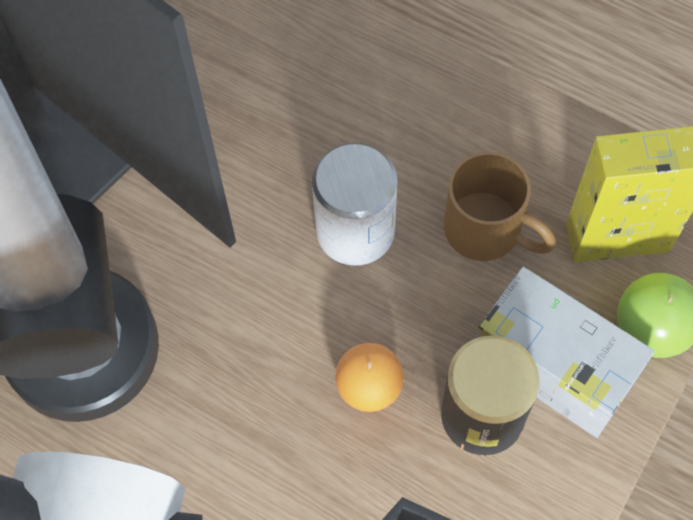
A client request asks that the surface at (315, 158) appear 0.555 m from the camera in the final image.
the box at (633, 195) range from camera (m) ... 1.027
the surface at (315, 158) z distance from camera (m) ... 1.197
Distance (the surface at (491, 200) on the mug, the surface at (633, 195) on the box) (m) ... 0.177
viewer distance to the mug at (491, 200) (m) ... 1.172
